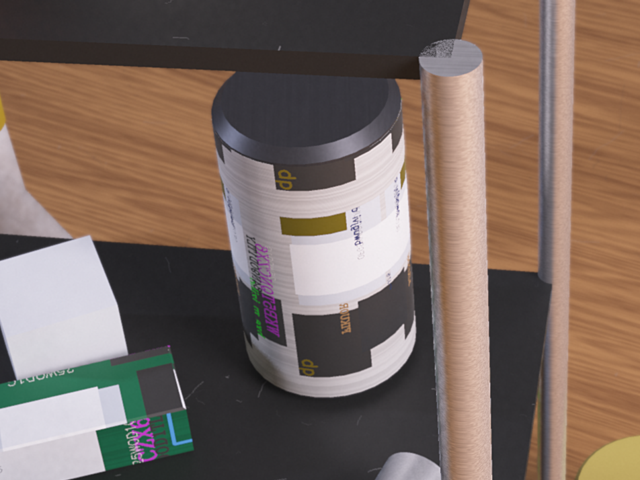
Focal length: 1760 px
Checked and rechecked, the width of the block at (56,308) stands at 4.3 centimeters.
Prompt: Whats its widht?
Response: 4.3 centimeters

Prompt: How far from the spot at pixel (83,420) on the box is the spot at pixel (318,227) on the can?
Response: 11.5 centimeters

